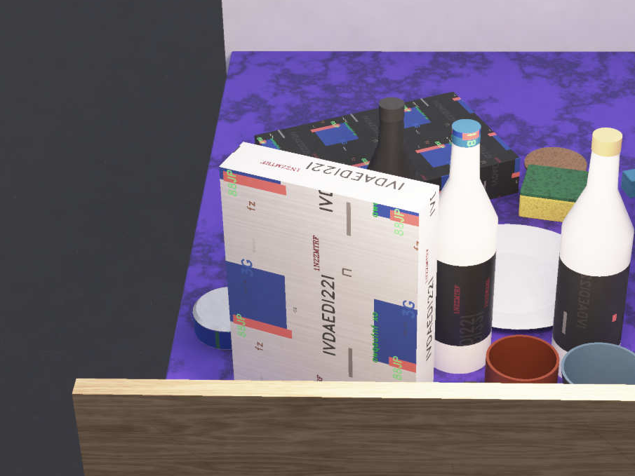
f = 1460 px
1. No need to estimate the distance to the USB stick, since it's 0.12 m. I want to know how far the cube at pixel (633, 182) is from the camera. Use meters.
Along the camera's viewing axis, the cube at pixel (633, 182) is 1.93 m out.
